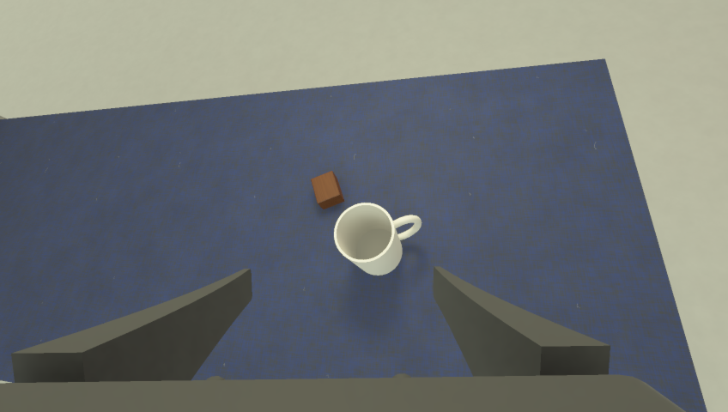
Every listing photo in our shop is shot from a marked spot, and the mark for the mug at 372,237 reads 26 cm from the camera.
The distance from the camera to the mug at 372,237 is 26 cm.
